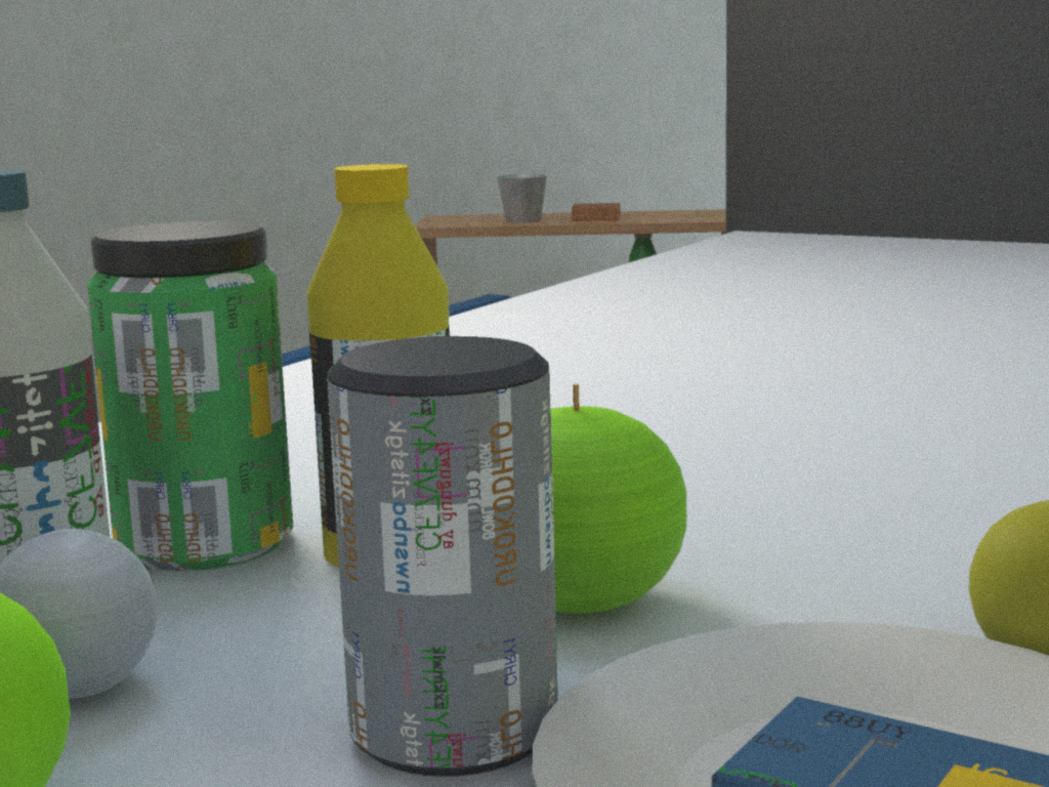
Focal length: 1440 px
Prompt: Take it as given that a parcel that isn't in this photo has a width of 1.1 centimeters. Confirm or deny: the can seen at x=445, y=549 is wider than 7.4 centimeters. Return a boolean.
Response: False

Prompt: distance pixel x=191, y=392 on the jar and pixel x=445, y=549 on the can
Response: 21.5 centimeters.

